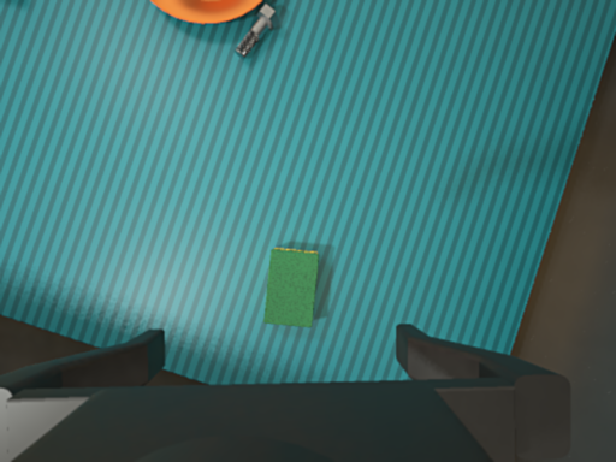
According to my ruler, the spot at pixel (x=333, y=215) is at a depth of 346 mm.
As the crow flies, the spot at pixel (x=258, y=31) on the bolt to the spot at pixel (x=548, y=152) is 349 mm.
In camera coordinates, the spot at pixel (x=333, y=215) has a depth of 346 mm.
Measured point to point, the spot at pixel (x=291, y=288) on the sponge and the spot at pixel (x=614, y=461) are 315 mm apart.
